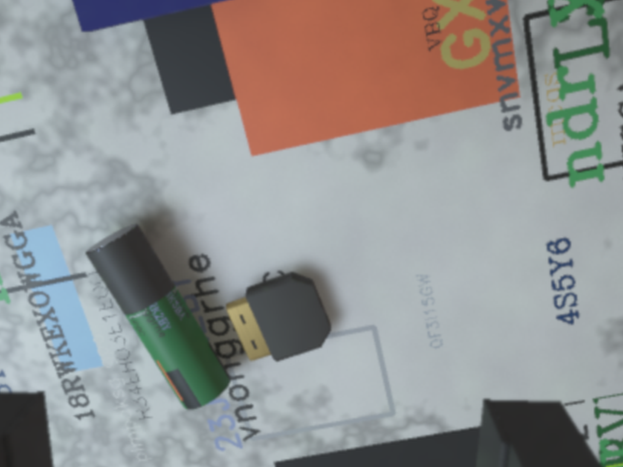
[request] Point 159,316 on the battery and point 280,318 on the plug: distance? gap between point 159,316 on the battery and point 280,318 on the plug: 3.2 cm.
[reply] 3.2 cm
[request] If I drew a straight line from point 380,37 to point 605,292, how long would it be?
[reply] about 9.2 cm
